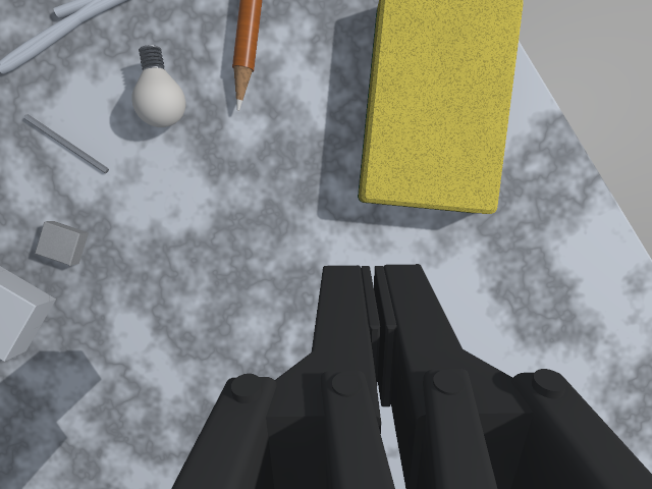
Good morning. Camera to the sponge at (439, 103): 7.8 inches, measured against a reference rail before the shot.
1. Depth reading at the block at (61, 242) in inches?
8.6 inches
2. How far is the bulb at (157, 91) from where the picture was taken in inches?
7.8 inches
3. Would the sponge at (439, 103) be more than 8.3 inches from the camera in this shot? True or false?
false
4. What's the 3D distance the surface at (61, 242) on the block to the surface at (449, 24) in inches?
8.2 inches
